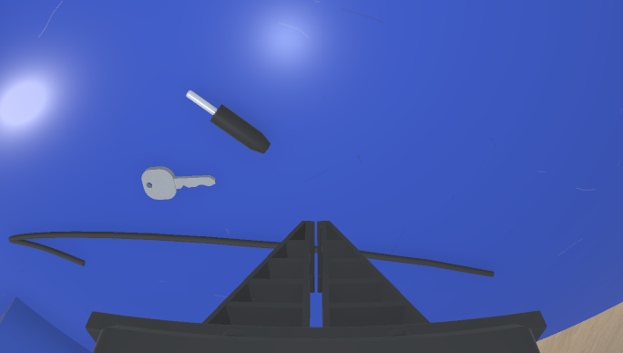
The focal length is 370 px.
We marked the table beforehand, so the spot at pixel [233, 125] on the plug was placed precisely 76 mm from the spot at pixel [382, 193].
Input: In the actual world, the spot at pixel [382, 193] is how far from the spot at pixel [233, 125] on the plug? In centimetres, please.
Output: 7.6 centimetres.
